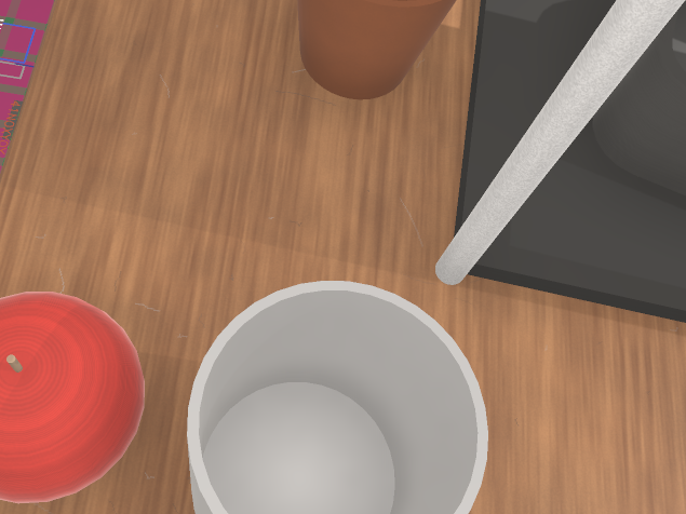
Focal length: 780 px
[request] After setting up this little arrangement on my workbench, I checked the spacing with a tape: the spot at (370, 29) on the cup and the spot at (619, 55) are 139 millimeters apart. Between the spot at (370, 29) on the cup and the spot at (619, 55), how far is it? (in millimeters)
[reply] 139
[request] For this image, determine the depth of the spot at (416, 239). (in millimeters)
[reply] 356
